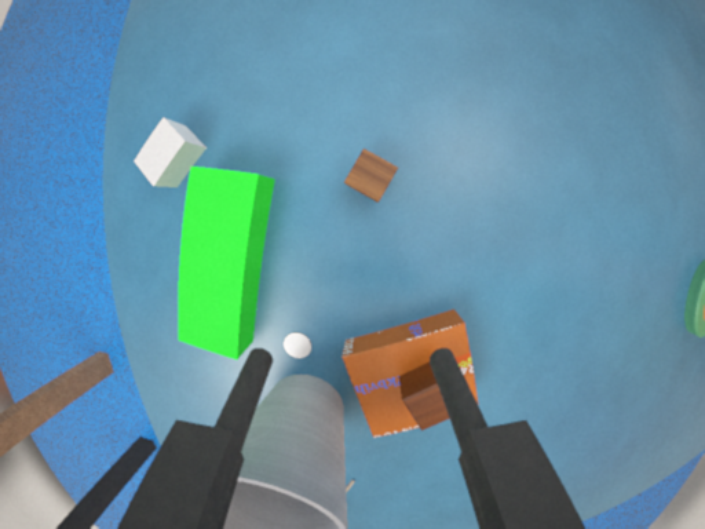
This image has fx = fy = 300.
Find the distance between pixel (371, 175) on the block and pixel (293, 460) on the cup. 0.154 metres
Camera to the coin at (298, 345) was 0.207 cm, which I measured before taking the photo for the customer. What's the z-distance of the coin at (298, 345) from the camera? That 0.207 cm doesn't fit this picture. I'd estimate 0.207 metres.
